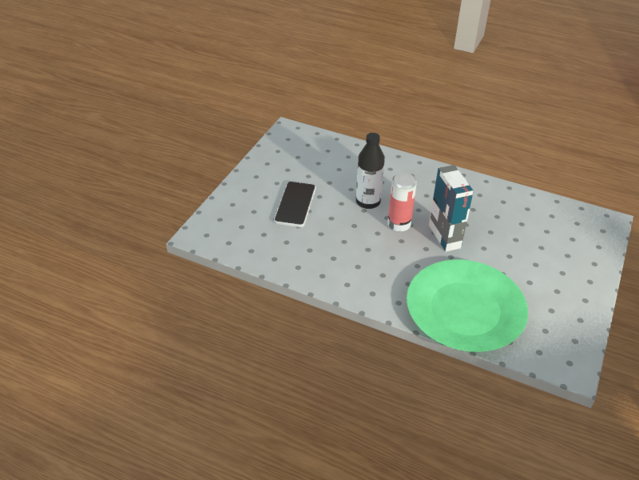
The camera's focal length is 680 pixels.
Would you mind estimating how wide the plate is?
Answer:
The true width of the plate is 0.24 m.
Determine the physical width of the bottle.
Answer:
The width across the bottle works out to 0.06 m.
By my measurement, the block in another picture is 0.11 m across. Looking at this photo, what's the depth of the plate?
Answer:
The camera is separated from the plate by 1.39 m.
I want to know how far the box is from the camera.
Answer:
Measured from the camera, the box is 1.42 m away.
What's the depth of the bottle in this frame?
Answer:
The z-distance from the camera to the bottle is 1.53 m.
